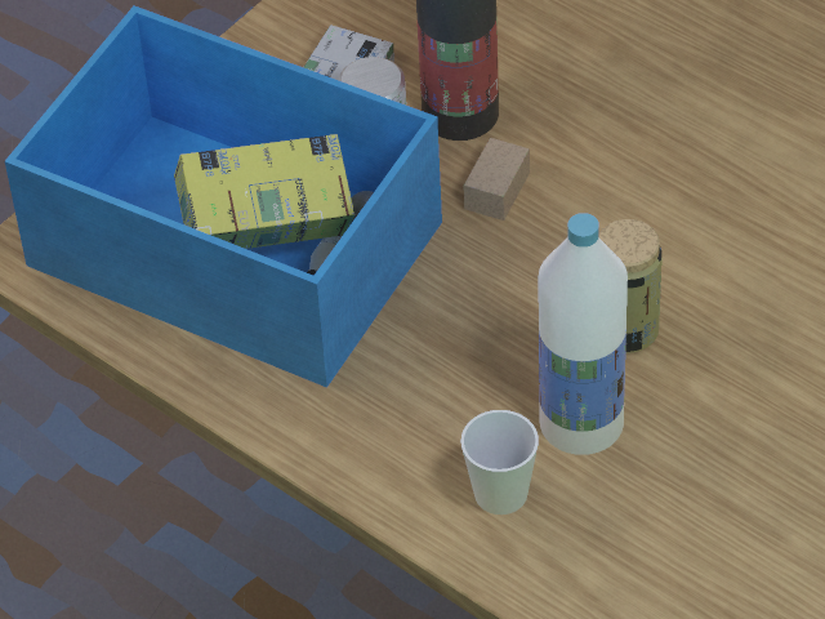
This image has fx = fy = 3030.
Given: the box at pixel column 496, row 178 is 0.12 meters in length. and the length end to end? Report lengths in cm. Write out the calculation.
Physical size = 12.0 cm (as stated)
Answer: 12.0 cm
